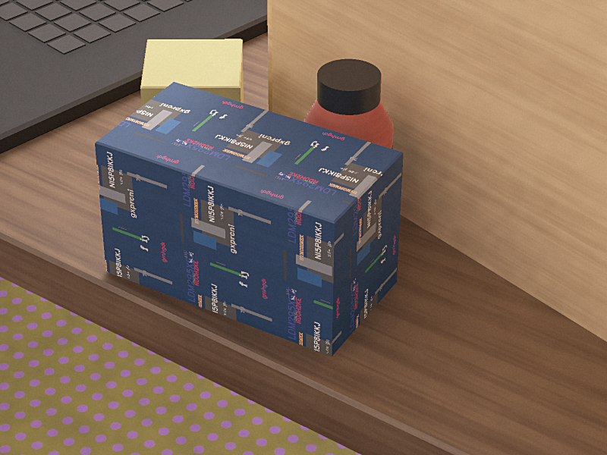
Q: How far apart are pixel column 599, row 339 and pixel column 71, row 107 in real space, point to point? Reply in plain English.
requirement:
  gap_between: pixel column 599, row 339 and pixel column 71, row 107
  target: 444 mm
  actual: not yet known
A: As the crow flies, pixel column 599, row 339 to pixel column 71, row 107 is 323 mm.
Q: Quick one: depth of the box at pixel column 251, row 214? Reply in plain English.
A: The distance between the lens and the box at pixel column 251, row 214 is 673 mm.
